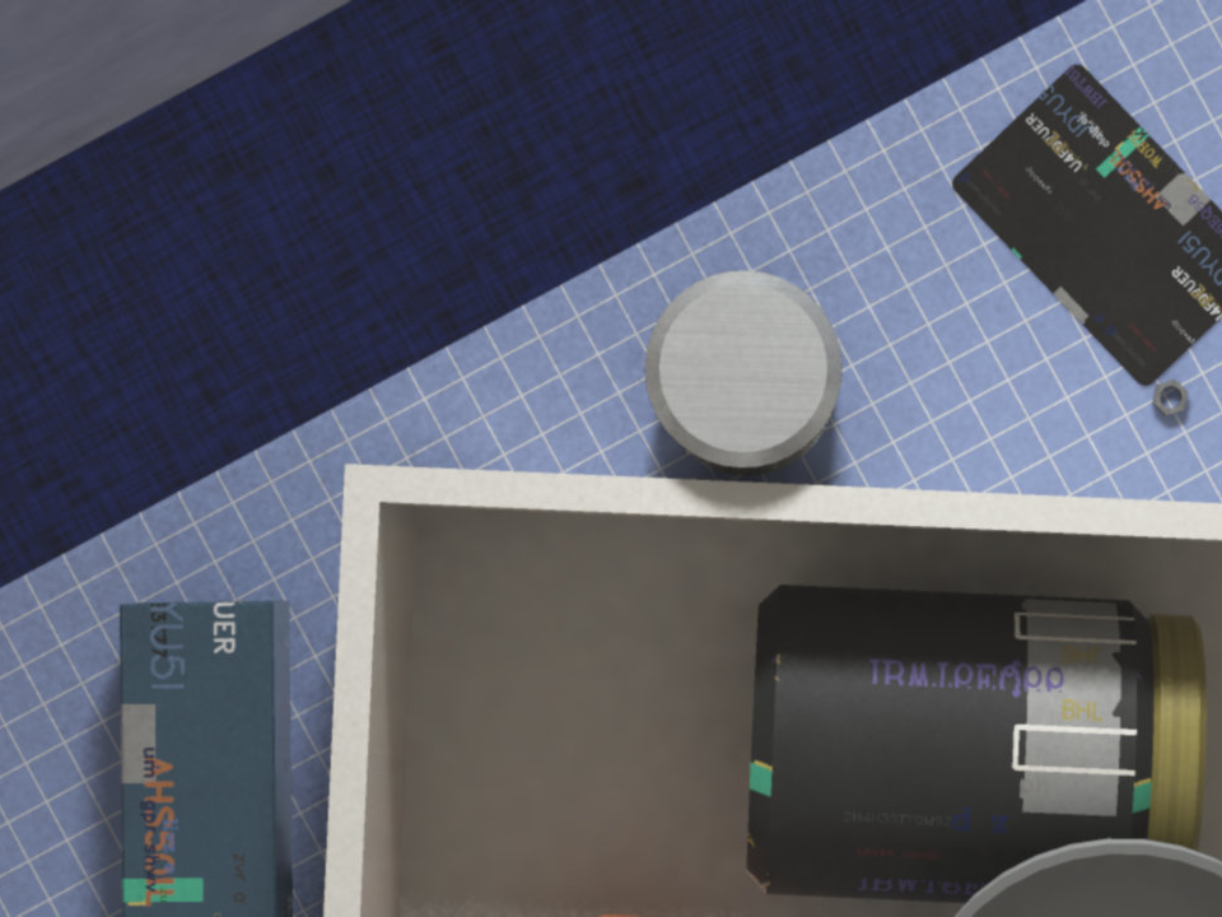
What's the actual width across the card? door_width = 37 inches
2.1 inches

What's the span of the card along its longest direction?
3.4 inches

